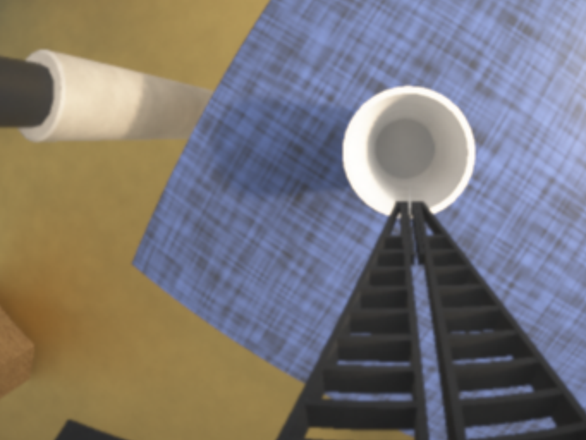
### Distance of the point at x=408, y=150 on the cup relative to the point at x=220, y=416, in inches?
That's roughly 56.1in.

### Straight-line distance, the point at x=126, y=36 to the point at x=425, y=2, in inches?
Looks like 48.9in.

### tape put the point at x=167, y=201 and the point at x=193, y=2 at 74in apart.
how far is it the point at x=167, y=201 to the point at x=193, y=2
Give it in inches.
Straight line: 74in.

